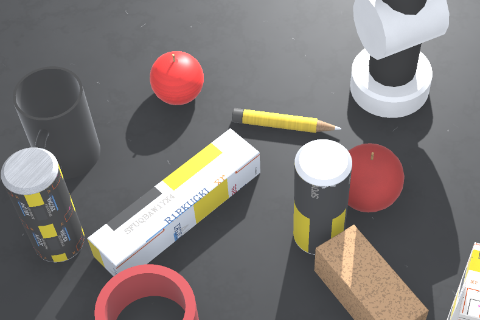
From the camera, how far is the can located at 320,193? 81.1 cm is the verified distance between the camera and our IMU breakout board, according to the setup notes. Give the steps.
Actual span ≈ 5.1 cm
Opposite edges: (293, 196), (348, 197)
Apparent span = √((348 − 293)² + (197 − 196)²) = 55 px
Focal length ≈ 890 px
Depth = focal length × actual span / apparent span = 890 × 5.1 / 55 = 82.5 cm
